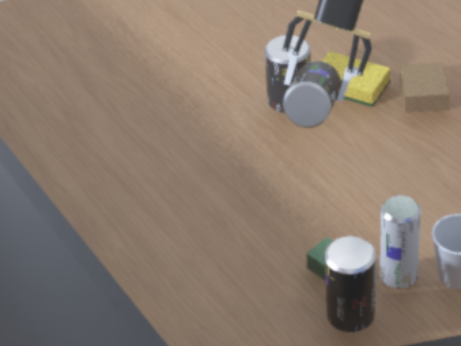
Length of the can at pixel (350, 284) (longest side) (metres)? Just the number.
0.13

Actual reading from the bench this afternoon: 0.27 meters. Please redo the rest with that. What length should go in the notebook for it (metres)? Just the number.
0.27

